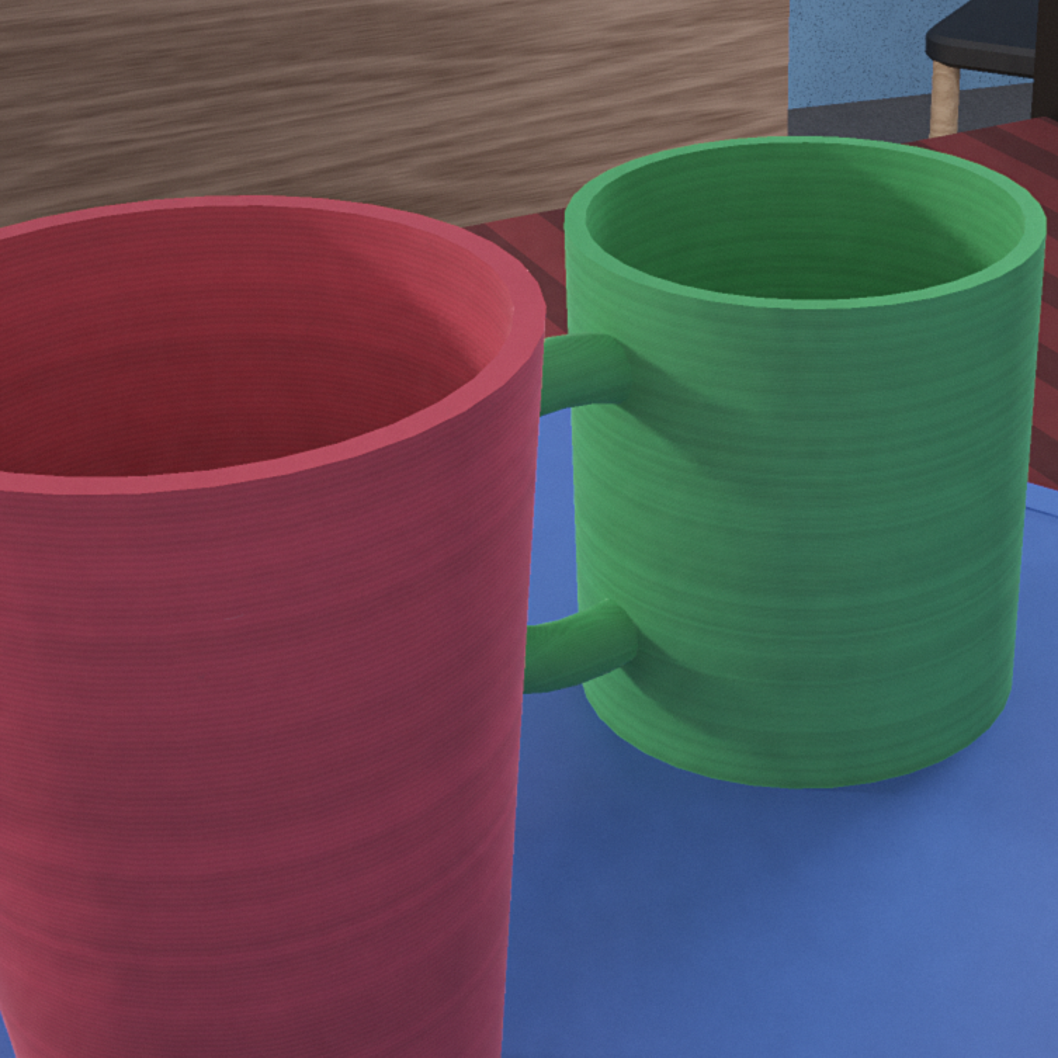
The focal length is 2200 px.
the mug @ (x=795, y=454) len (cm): 10.2
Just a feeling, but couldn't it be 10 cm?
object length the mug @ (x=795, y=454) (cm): 10.2
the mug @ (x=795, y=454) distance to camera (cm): 29.8
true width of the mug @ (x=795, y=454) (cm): 6.7
